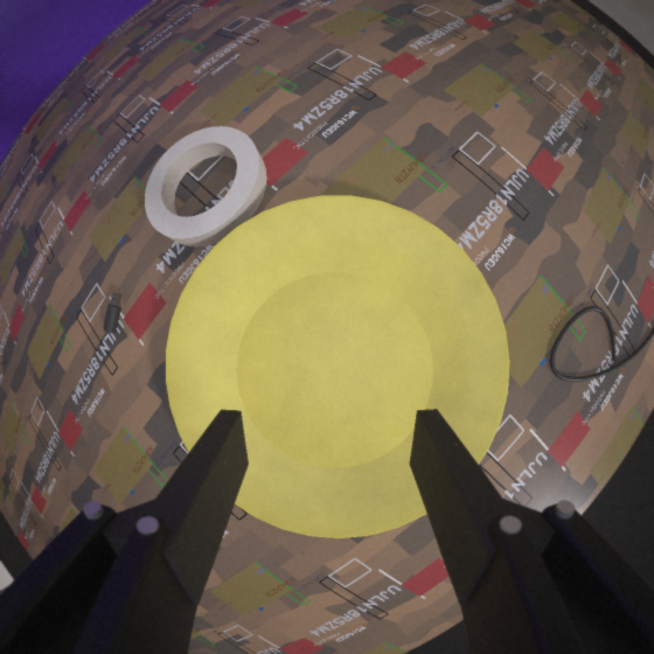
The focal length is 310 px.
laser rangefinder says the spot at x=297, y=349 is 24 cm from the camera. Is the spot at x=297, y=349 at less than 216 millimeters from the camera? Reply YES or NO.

NO.

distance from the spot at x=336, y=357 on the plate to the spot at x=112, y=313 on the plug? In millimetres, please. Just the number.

217

